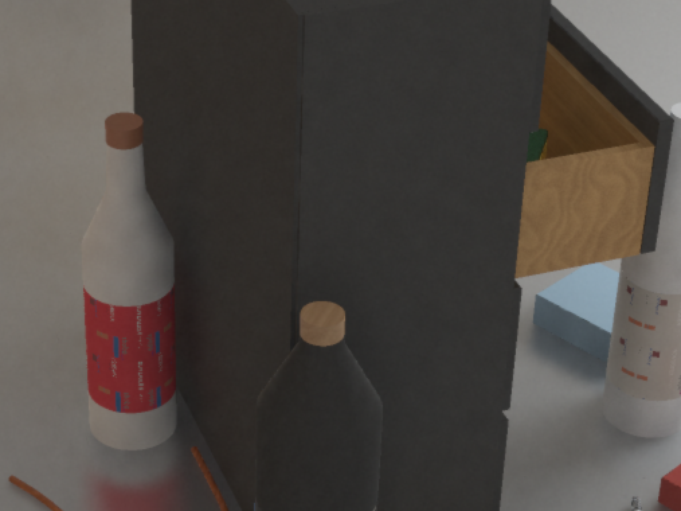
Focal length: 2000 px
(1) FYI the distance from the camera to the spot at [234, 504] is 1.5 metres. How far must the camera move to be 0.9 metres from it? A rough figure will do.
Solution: 0.6 metres
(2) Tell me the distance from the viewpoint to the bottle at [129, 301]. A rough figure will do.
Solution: 1.5 metres
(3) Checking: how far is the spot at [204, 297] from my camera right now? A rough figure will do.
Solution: 1.5 metres
